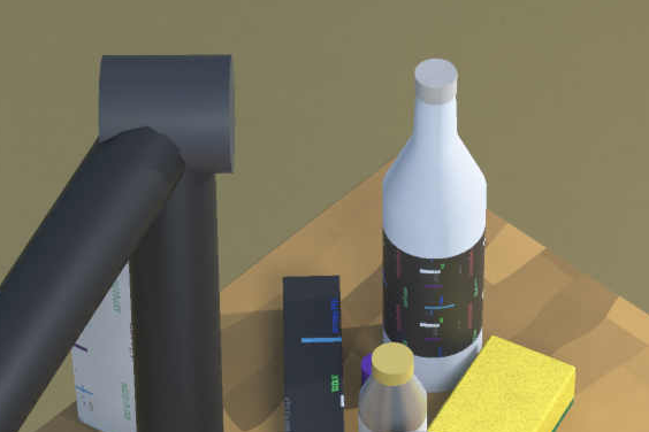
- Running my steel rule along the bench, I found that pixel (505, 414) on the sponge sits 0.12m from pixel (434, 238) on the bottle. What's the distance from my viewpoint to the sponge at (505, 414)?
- 1.89m
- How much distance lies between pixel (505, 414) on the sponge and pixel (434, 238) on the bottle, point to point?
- 0.12m
